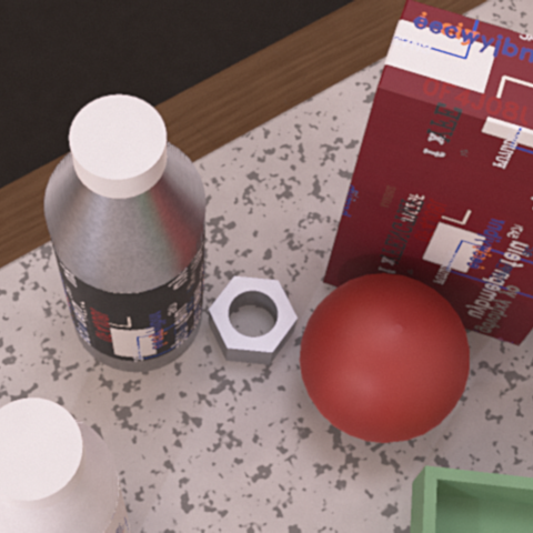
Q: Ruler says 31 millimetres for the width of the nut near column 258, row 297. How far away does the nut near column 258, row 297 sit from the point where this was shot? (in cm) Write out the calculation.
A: Real size: about 3.1 cm (your figure)
Edge pixels: (209, 316), (294, 324)
Size in the image = sqrt((294 - 209)^2 + (324 - 316)^2) = 85 px
Focal length: about 1160 px
Distance from the camera = focal length * real size / size in the image = 1160 * 3.1 / 85 = 42.3 cm
